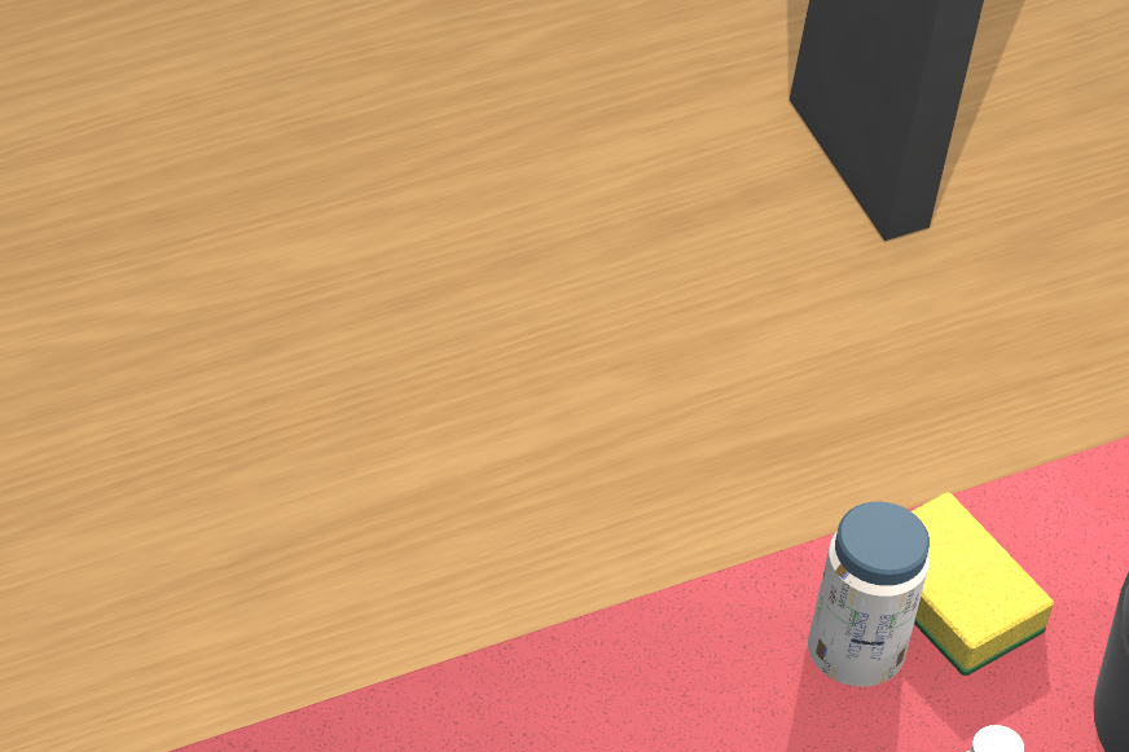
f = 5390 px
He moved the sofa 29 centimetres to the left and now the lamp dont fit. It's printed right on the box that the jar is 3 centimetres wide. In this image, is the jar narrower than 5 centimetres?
Yes.

